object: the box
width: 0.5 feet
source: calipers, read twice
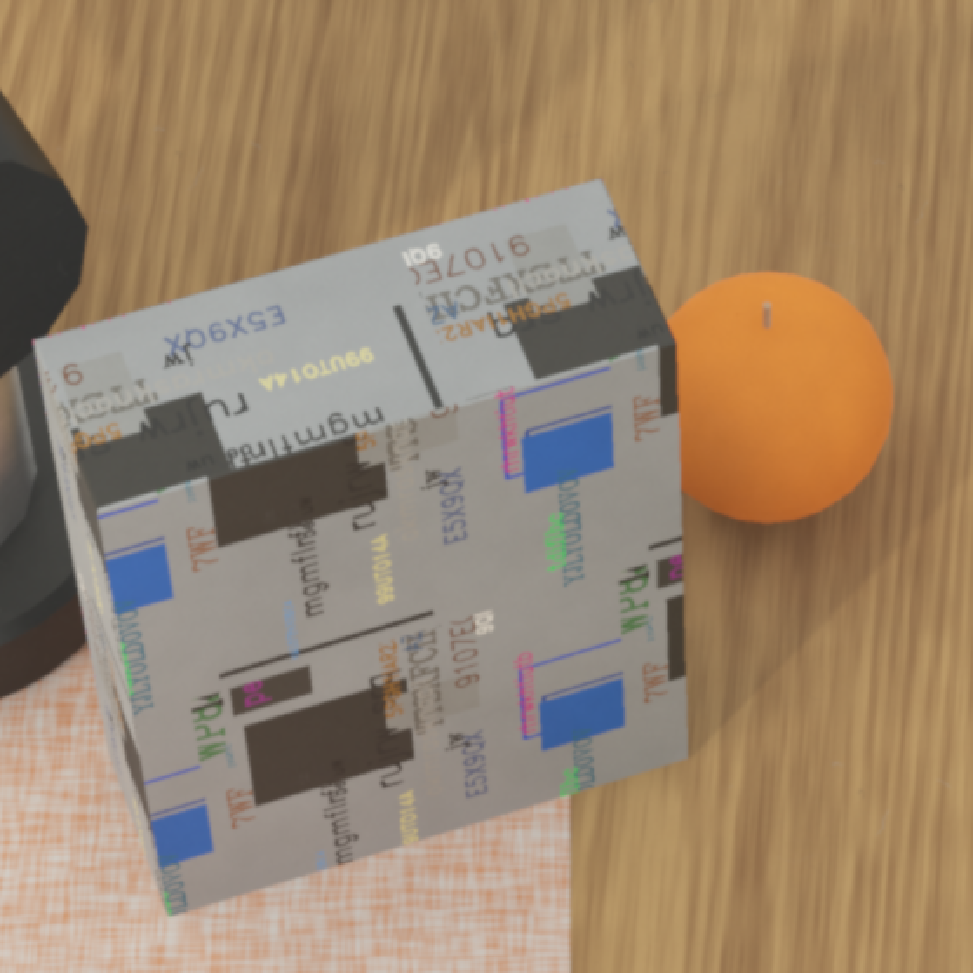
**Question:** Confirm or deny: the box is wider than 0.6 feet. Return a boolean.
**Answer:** False

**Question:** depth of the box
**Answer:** About 4.3 feet.

